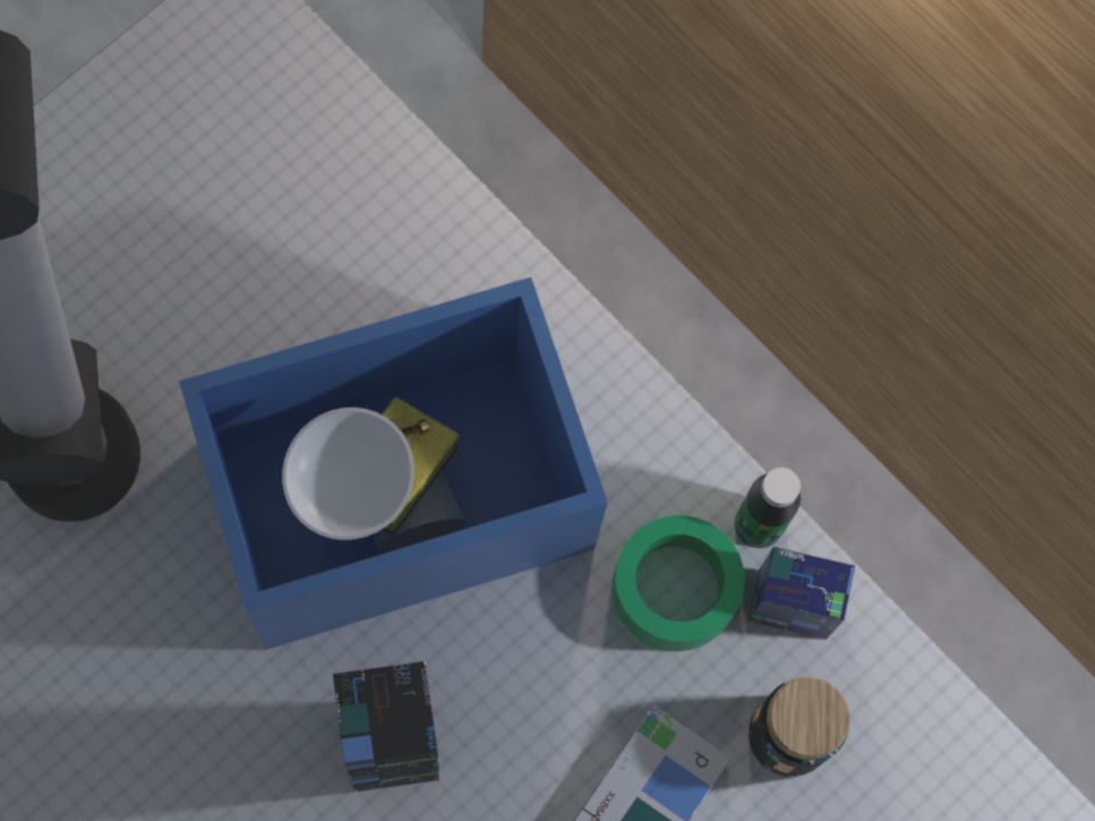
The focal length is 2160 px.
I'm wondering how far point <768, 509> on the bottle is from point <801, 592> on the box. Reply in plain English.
Looks like 0.07 m.
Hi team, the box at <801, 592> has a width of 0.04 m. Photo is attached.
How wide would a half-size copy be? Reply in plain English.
Going by the figure you gave, it's 0.02 m.
